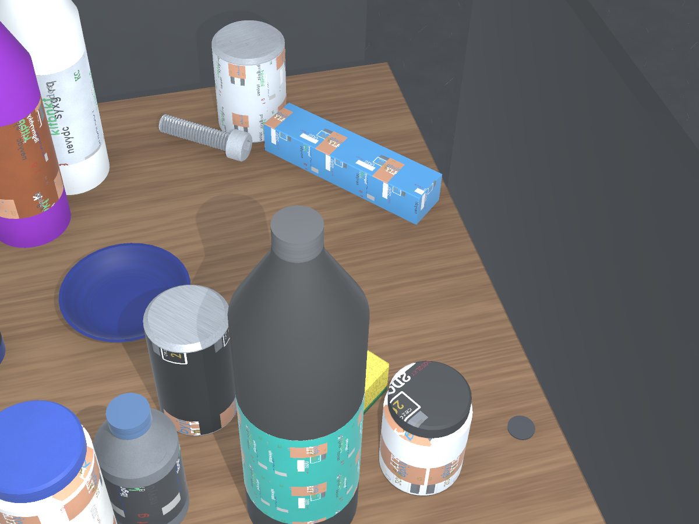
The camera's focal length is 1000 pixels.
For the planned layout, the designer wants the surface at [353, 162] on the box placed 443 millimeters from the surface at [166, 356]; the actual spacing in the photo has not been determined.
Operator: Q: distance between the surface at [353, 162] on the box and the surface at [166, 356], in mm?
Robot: 337
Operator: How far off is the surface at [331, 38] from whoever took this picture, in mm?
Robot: 1289
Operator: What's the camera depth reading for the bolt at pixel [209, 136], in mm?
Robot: 1047
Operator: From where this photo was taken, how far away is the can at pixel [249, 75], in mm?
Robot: 1003
